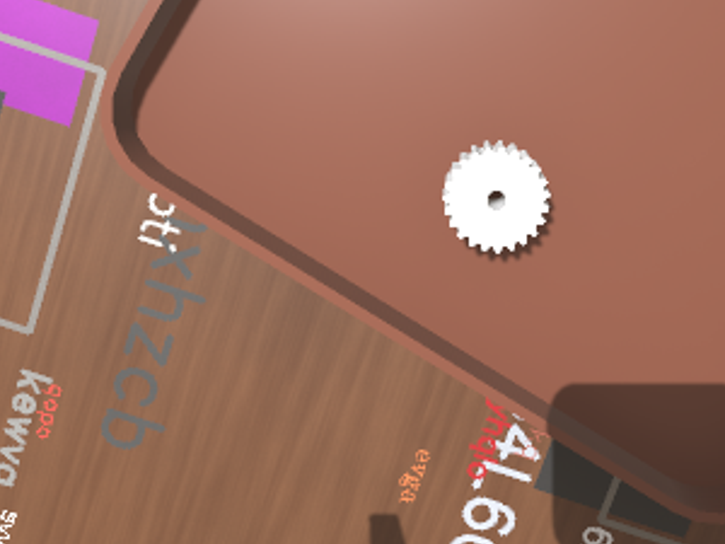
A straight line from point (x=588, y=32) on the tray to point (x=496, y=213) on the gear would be 5.8 centimetres long.
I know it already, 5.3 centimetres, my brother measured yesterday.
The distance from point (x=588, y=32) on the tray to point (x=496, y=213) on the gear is 5.3 centimetres.
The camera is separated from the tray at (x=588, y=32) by 23.4 centimetres.
